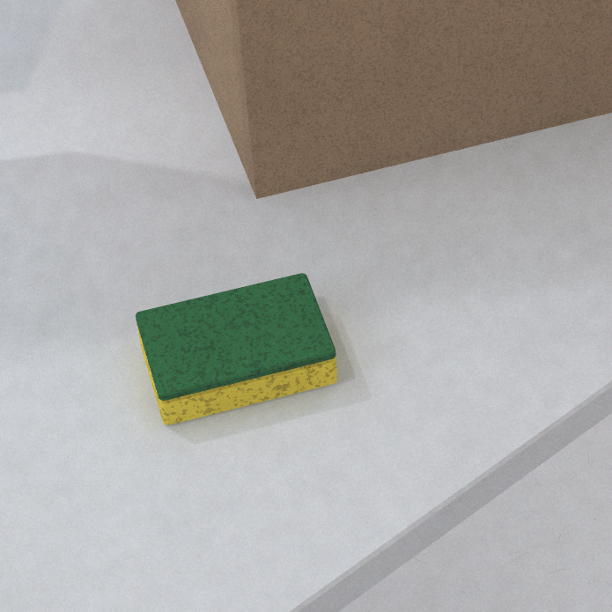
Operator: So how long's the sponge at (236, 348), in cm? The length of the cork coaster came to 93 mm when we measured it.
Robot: Roughly 10.3 cm.
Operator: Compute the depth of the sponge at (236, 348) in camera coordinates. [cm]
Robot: Roughly 104.8 cm.
